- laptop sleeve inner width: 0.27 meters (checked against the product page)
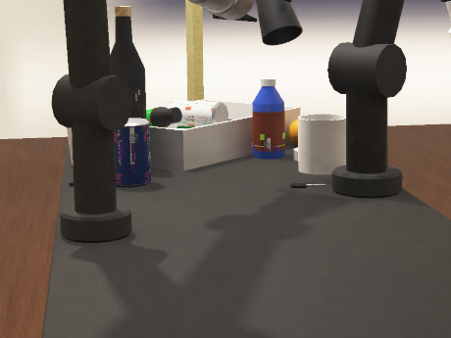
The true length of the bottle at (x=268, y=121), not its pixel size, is 0.15 meters.
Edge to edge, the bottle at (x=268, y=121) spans 0.06 meters.
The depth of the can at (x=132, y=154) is 1.65 meters.
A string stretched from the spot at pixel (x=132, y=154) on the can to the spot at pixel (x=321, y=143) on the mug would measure 0.34 meters.
